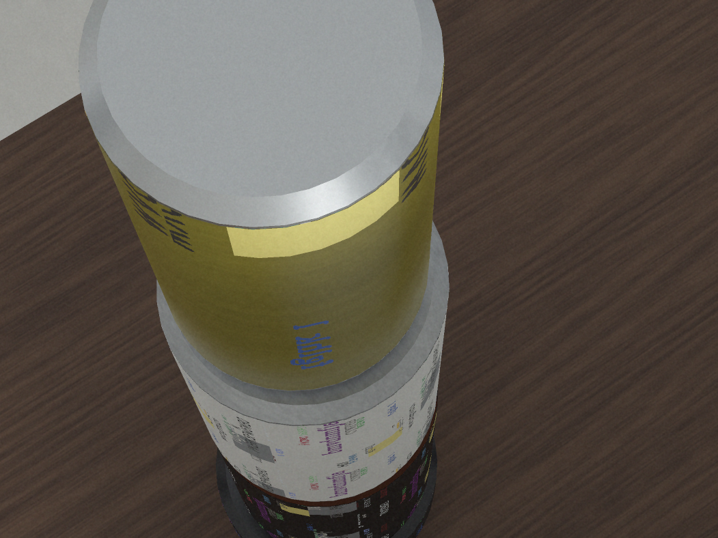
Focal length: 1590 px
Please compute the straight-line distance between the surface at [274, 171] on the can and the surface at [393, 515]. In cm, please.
29.9cm
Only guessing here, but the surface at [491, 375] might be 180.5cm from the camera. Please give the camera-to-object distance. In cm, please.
65.2cm
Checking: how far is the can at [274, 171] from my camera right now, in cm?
27.6cm
